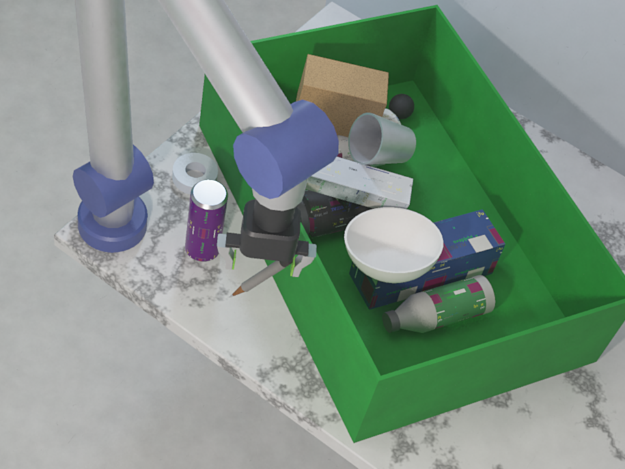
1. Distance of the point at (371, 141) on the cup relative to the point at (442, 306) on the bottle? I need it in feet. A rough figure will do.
Just about 1ft.
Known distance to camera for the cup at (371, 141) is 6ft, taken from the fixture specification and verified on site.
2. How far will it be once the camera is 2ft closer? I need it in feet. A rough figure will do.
That comes to 4ft.
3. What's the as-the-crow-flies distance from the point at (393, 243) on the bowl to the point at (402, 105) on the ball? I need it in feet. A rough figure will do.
It comes to 1ft.
